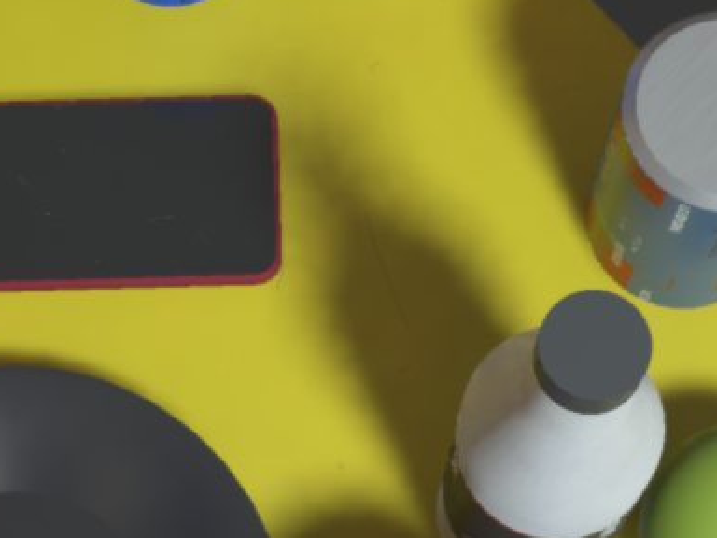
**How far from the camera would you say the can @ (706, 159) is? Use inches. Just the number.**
33.9

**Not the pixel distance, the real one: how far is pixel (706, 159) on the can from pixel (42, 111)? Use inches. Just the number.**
9.9

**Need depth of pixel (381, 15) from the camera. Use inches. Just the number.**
39.5

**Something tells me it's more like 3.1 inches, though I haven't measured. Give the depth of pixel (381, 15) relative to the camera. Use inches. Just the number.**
39.5

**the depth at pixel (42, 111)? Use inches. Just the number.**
38.6

